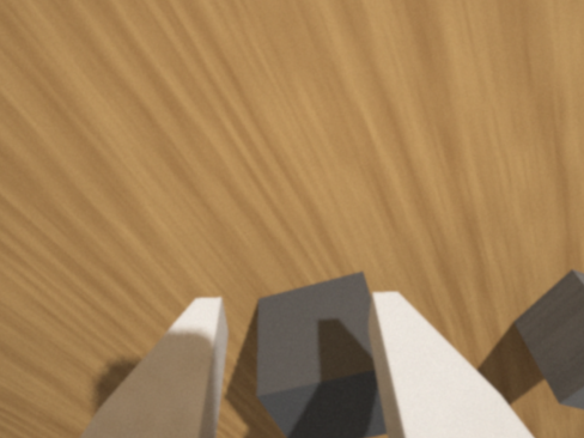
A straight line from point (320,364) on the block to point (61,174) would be 0.108 m long.
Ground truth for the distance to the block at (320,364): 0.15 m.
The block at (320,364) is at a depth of 0.15 m.
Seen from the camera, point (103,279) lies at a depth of 0.173 m.
